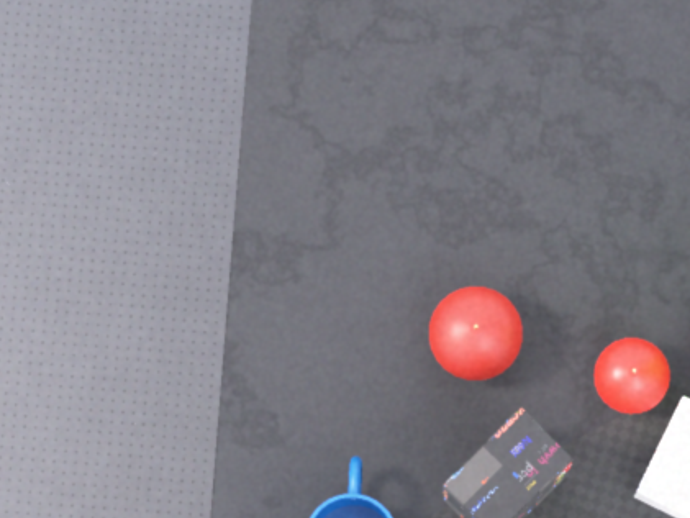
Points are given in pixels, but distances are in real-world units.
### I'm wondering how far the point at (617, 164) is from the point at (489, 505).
38 cm.

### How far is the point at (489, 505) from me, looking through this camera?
314 cm.

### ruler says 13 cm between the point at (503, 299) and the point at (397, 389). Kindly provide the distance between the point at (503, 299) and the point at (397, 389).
13 cm.

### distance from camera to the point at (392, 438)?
323 cm.

